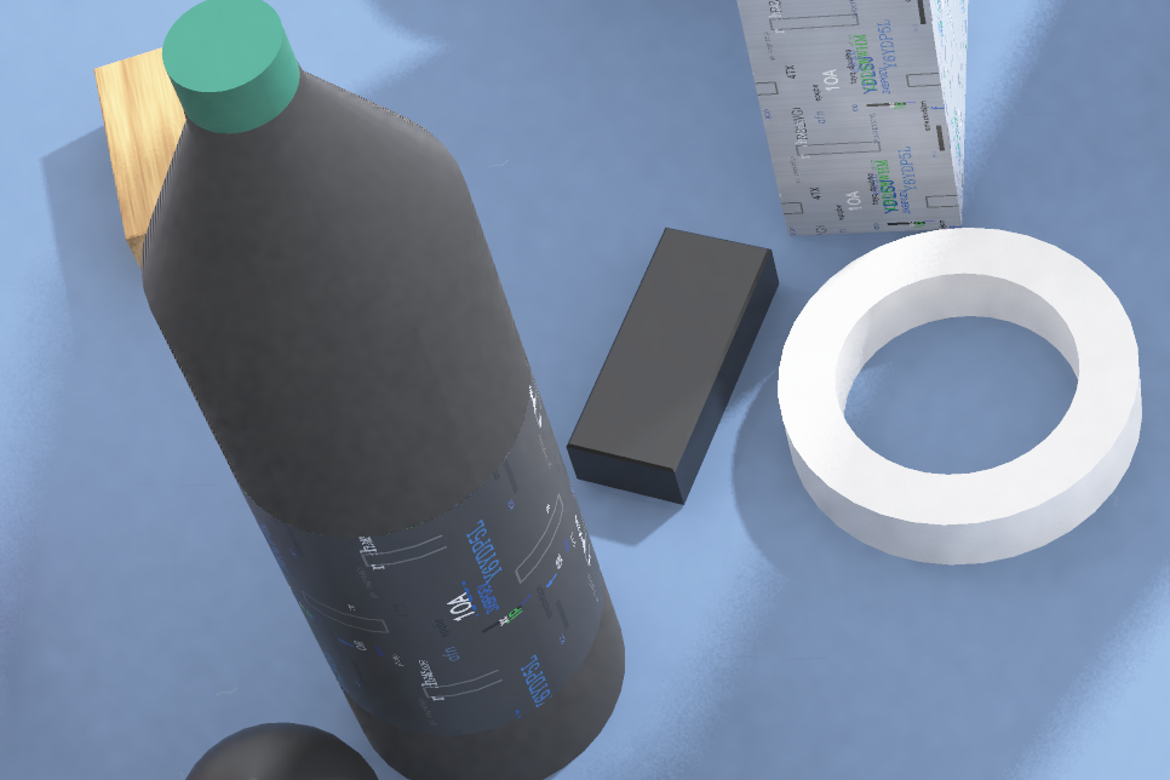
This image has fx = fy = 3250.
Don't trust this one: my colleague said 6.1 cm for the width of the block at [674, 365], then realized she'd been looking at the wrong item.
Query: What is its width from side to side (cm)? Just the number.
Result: 4.1
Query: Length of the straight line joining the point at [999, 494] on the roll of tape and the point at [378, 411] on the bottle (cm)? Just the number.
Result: 24.9
